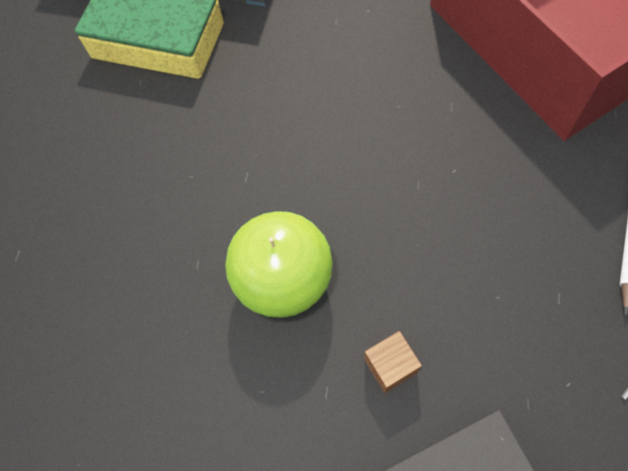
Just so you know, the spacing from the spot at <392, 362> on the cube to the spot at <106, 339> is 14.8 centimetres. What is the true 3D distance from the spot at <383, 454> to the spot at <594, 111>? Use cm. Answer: 22.3
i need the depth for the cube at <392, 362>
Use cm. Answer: 27.8
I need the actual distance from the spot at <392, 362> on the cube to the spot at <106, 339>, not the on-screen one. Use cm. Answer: 14.8
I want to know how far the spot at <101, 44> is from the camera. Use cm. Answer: 36.9
